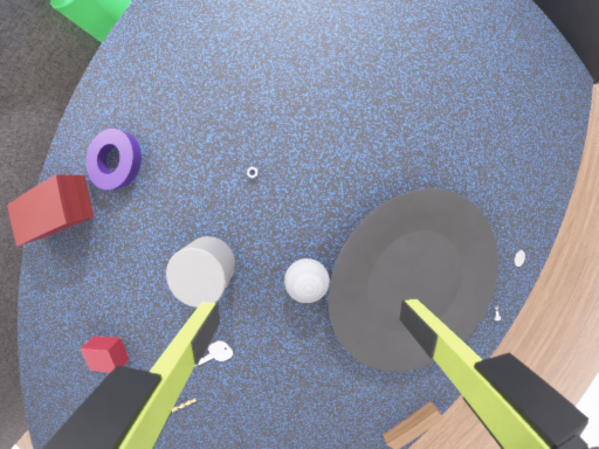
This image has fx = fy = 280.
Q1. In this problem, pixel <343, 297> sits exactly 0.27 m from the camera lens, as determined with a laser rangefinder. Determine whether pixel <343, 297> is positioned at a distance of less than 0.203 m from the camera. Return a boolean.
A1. False

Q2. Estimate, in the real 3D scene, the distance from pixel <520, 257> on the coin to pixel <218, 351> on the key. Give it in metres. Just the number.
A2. 0.408

